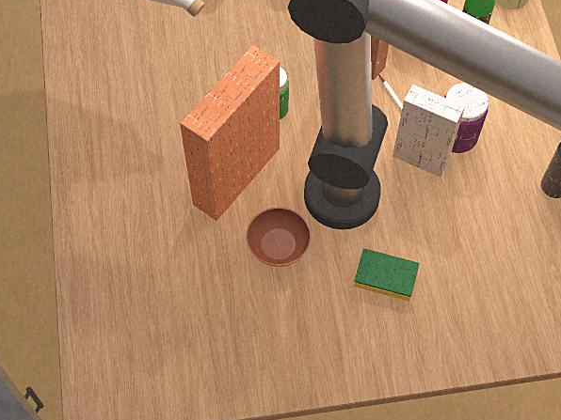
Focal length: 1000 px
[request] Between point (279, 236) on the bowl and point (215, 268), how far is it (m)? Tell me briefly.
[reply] I get 0.13 metres.
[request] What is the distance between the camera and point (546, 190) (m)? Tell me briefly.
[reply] 1.83 metres from the camera.
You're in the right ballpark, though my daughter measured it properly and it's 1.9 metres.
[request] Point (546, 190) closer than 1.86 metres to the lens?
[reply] No.
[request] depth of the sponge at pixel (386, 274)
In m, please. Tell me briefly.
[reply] The camera is 1.81 metres from the sponge at pixel (386, 274).
